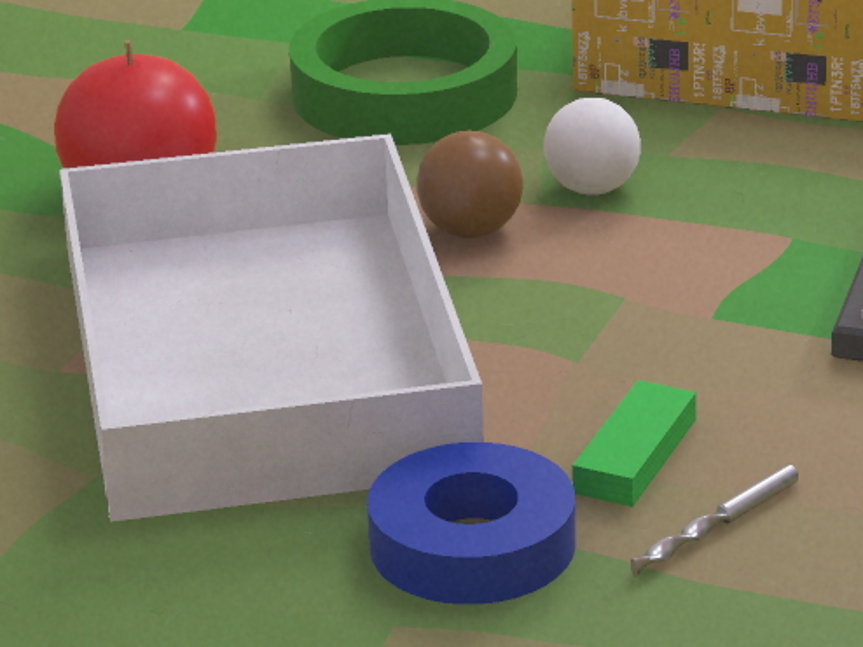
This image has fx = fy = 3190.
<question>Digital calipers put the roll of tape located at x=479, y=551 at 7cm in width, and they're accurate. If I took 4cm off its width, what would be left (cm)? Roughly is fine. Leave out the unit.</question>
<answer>3</answer>
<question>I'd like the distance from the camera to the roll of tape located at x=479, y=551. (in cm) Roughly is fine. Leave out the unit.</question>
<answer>108</answer>
